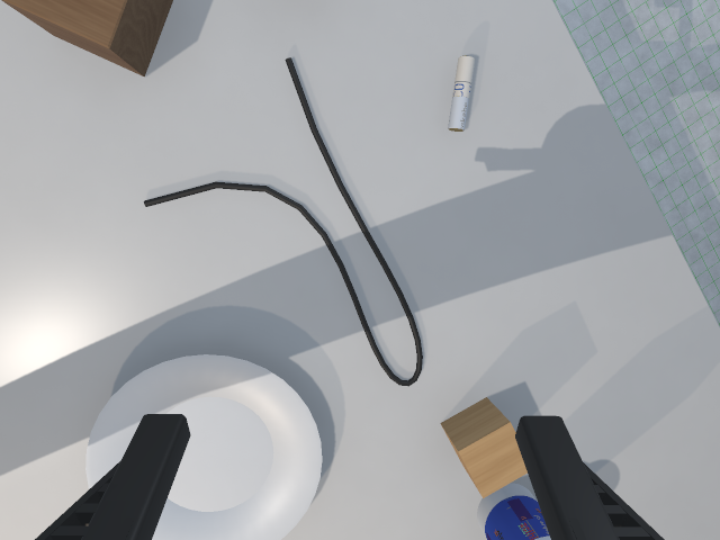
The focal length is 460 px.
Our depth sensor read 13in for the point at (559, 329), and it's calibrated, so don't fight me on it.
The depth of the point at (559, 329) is 13in.
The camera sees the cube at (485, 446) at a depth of 12in.
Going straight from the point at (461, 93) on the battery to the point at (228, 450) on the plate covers 11in.
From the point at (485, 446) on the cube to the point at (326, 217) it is 7in.
